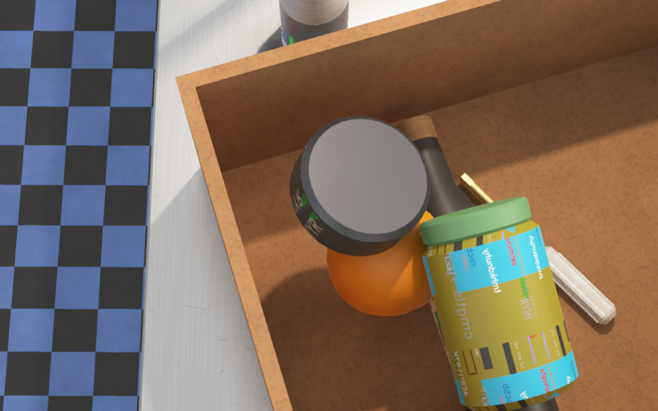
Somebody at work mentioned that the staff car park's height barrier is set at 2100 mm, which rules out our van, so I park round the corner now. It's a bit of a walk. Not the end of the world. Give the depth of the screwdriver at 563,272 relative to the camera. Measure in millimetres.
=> 916 mm
